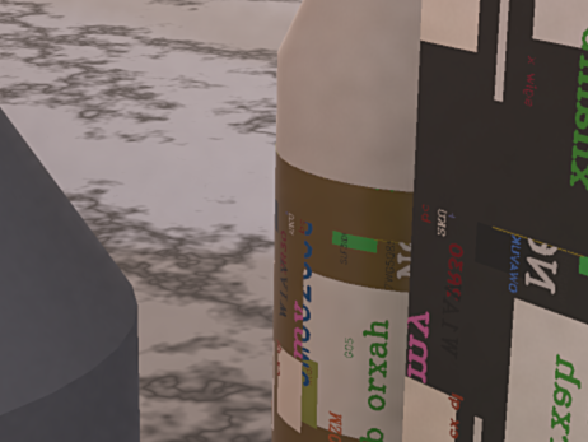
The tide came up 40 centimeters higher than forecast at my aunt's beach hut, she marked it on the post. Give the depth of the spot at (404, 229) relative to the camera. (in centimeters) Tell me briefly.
23.9 centimeters from the camera.
